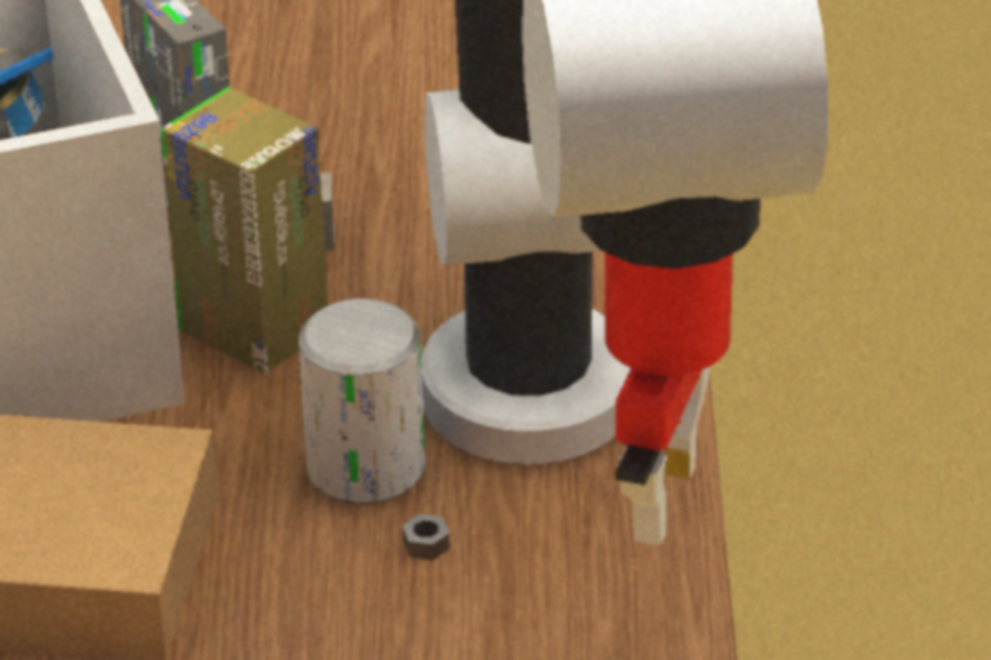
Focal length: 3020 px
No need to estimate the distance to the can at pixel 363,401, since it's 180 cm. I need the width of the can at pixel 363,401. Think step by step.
Depth = 180.0 cm (from the question)
Opposite edges: (303, 405), (420, 397)
Span in pixels = sqrt((420 - 303)^2 + (405 - 397)^2) = 117 px
Real span = depth * span in pixels / focal length = 180.0 * 117 / 3020 = 7.0 cm
